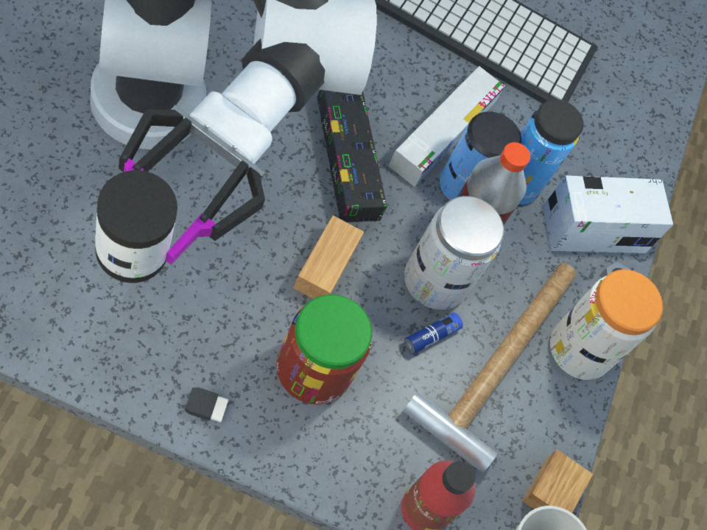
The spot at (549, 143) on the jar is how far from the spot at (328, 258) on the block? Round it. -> 0.3 meters.
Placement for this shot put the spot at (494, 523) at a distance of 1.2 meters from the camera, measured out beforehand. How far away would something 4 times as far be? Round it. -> 4.8 meters.
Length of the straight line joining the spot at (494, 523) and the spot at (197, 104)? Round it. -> 0.6 meters.
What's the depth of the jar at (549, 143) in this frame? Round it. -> 1.3 meters.
